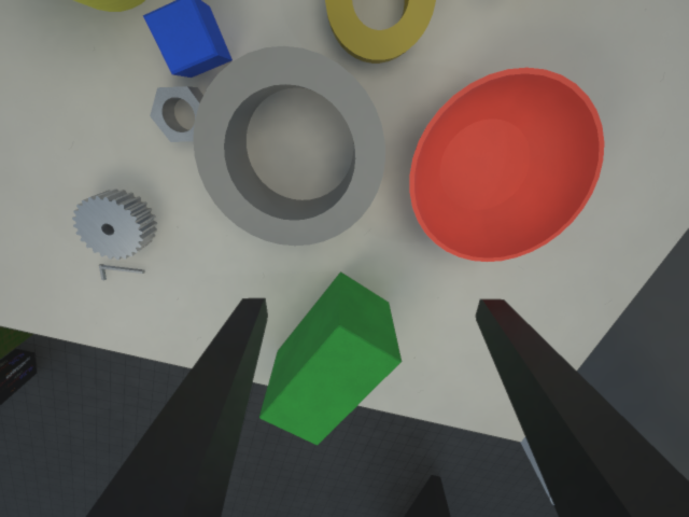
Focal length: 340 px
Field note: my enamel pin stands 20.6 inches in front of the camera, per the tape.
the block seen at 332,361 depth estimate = 8.8 inches
